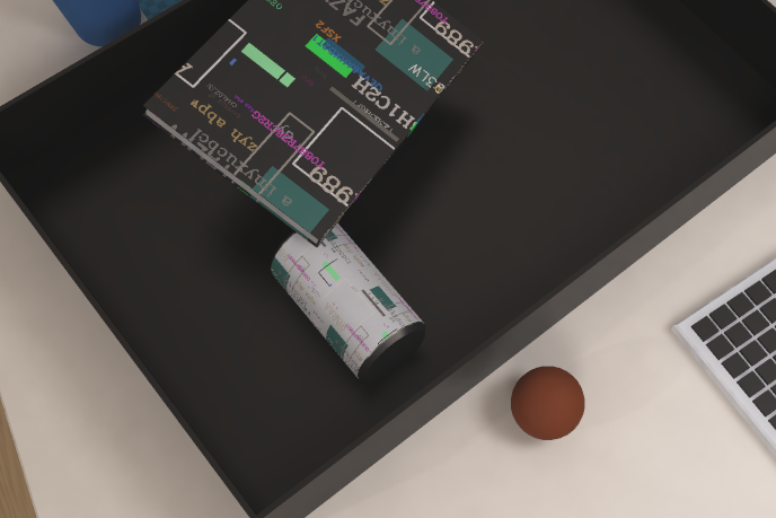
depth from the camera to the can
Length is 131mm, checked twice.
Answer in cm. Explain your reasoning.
True size ≈ 13.1 cm, as given
Edge pixels: (292, 232), (401, 363)
Size in pixels = √((401 − 292)² + (363 − 232)²) = 170 px
Focal length ≈ 990 px
Depth = focal length × true size ÷ size in pixels = 990 × 13.1 ÷ 170 = 76.3 cm
